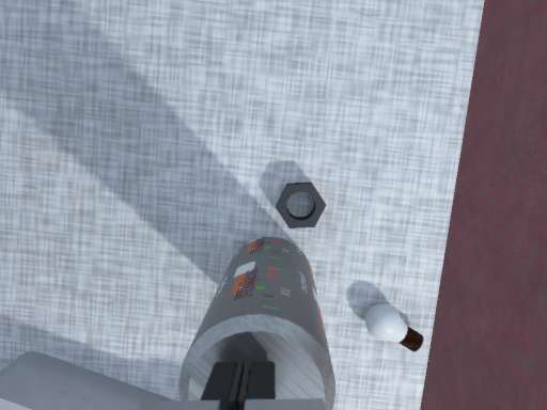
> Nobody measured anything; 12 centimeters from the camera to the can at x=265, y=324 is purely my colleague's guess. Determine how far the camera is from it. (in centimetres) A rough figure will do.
14 centimeters
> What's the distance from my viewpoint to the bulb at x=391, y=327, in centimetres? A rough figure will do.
26 centimeters
